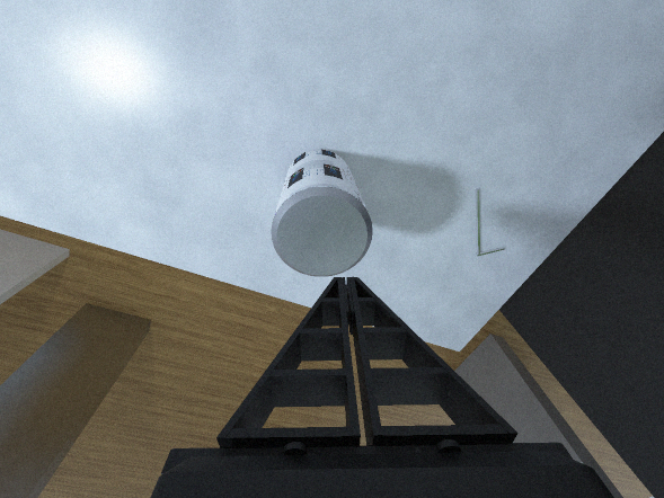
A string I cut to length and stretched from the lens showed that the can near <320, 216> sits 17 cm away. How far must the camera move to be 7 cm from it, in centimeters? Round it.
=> That would be 10 cm.
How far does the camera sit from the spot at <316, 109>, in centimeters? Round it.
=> Depth: 25 cm.
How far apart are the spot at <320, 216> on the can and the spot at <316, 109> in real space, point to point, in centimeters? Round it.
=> 13 cm
